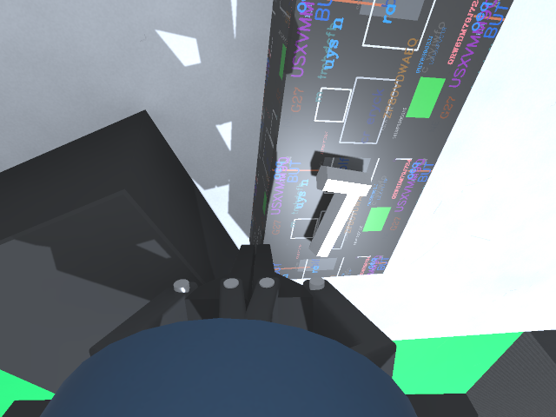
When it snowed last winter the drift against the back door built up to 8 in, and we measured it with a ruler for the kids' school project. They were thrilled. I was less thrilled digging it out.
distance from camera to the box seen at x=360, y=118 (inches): 4
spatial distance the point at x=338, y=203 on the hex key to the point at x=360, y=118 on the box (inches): 1
